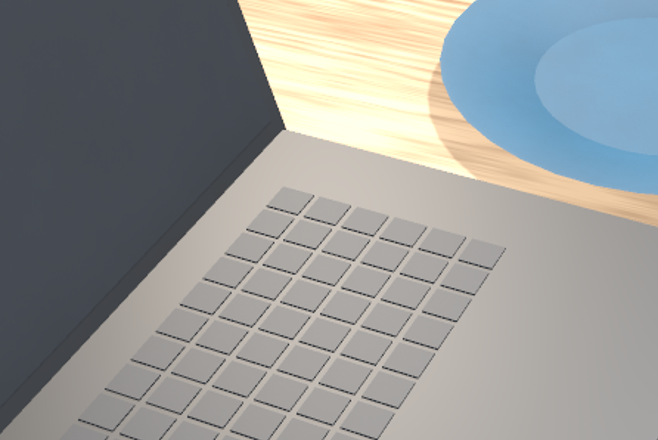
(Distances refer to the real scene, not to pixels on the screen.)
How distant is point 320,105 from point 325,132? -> The Euclidean distance from point 325,132 to point 320,105 measures 0.024 m.
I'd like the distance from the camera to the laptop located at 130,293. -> The distance from the camera to the laptop located at 130,293 is 0.723 m.
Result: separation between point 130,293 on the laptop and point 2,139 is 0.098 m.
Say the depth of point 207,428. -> Along the camera's viewing axis, point 207,428 is 0.654 m out.
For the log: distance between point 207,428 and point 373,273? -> The 3D distance between point 207,428 and point 373,273 comes to 0.113 m.
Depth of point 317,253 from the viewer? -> The depth of point 317,253 is 0.739 m.
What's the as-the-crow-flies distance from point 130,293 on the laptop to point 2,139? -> The straight-line distance between point 130,293 on the laptop and point 2,139 is 0.098 m.
